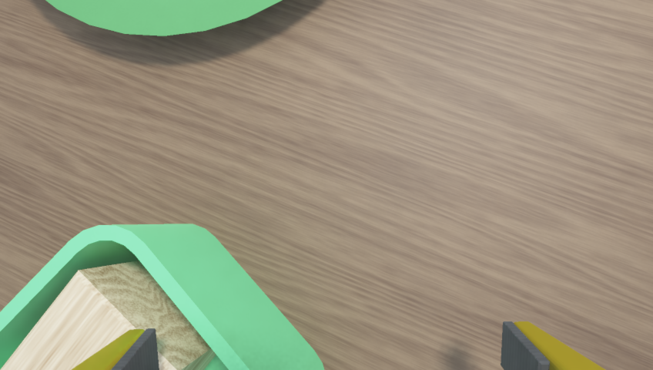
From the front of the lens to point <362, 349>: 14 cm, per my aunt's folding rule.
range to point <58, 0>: 15.3 cm
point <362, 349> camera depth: 14 cm
